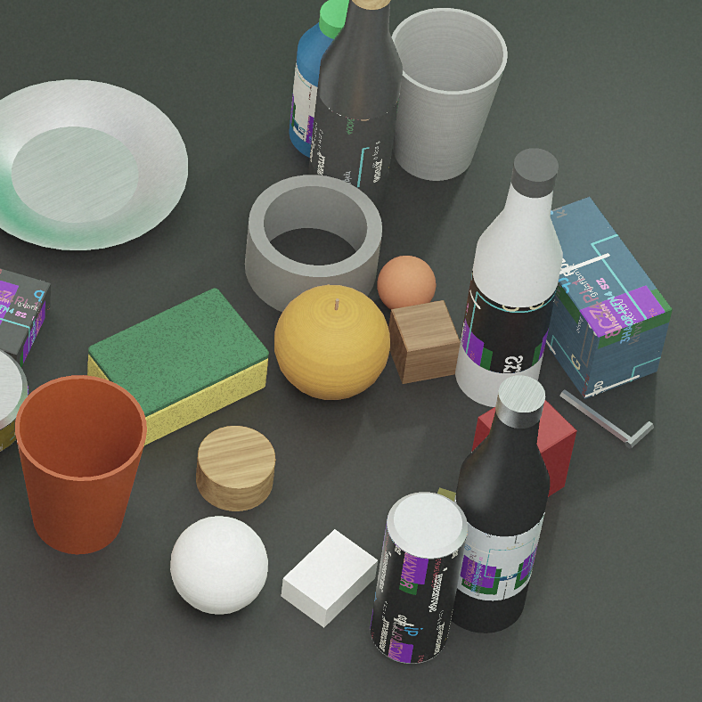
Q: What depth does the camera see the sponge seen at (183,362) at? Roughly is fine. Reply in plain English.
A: The camera is 2.5 m from the sponge seen at (183,362).
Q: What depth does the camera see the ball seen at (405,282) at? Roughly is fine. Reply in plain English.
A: About 2.5 m from the camera.
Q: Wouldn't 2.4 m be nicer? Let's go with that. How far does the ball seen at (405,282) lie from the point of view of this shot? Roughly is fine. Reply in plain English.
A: I'd say 2.5 m.
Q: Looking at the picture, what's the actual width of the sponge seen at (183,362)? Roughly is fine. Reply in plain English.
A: roughly 0.1 m
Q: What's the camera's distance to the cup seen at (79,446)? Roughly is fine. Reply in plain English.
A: Estimated at 2.4 m.
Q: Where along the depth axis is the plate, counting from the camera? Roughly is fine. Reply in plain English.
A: The depth is 2.7 m.
